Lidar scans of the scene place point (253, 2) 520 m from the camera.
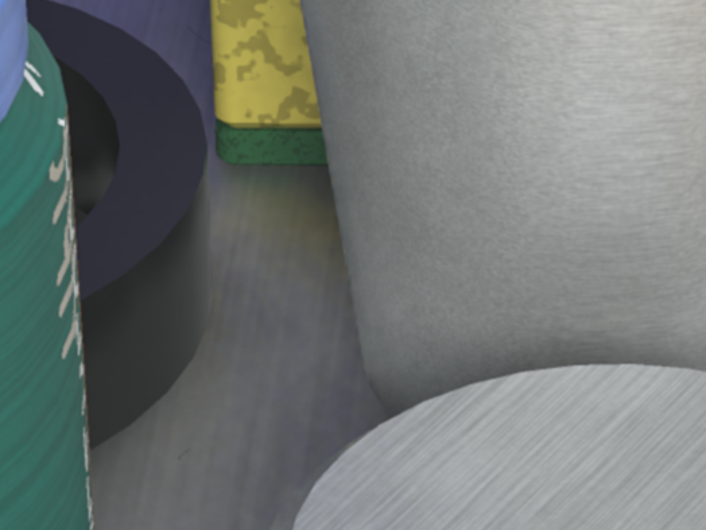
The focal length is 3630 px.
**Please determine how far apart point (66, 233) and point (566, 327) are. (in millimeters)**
Approximately 110 mm

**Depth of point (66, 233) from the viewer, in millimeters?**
Approximately 361 mm

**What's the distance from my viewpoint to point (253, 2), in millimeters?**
That 520 m doesn't fit this picture. I'd estimate 524 mm.

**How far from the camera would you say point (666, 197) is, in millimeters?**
Approximately 443 mm

